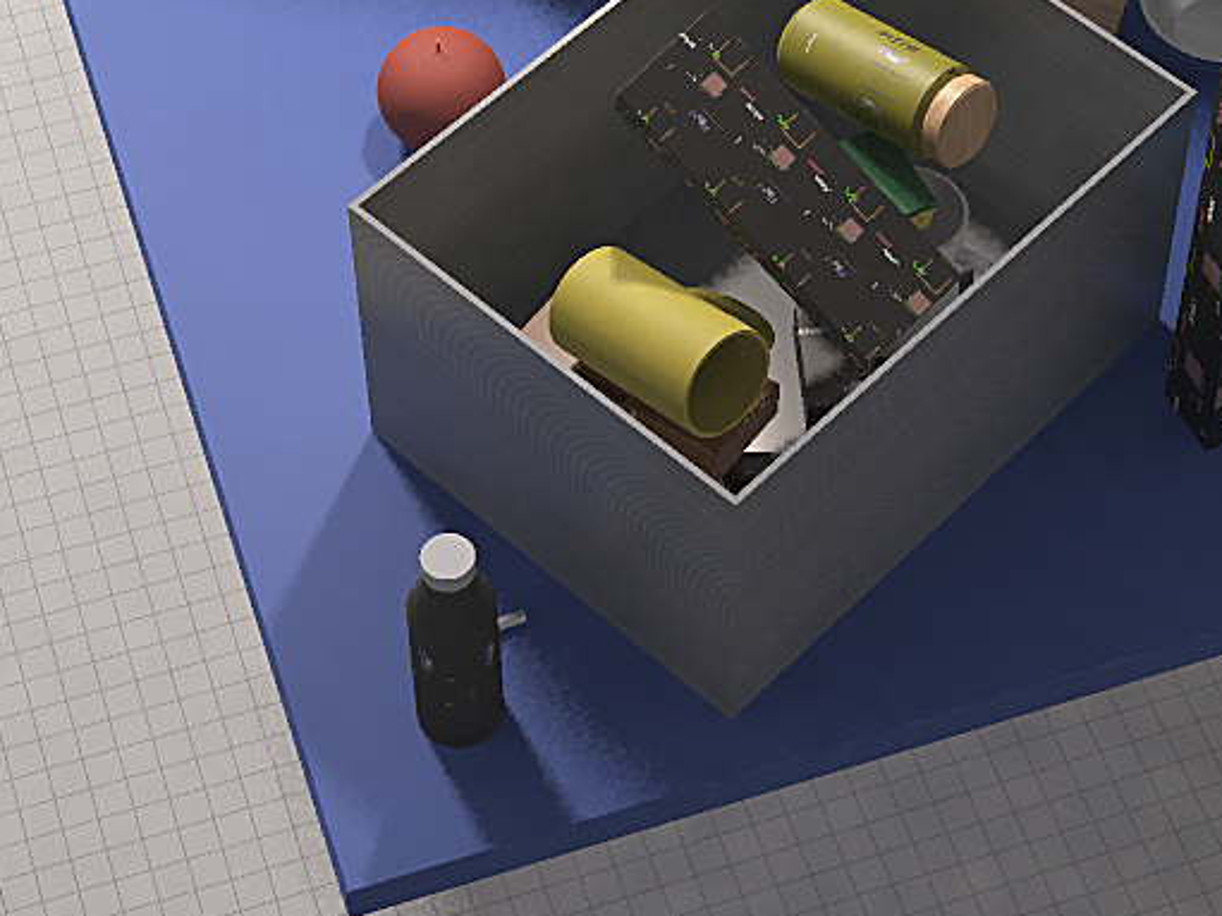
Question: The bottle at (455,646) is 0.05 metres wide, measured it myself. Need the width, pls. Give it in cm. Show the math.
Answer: True size ≈ 5.0 cm (from the question)
No estimate is needed, so the answer is 5.0 cm.
